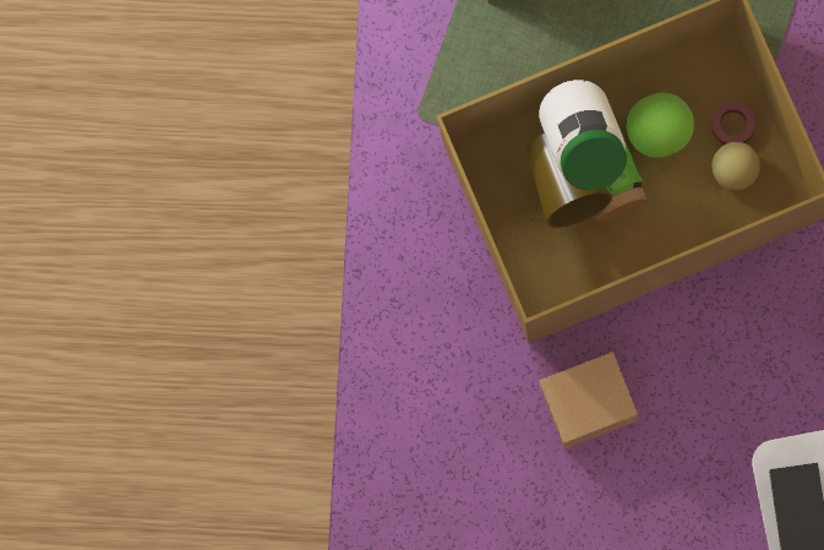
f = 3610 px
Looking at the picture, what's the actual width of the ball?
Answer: 5 cm.
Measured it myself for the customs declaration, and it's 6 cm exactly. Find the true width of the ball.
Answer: 6 cm.
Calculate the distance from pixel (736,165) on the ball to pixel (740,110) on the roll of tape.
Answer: 9 cm.
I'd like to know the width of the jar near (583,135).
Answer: 9 cm.
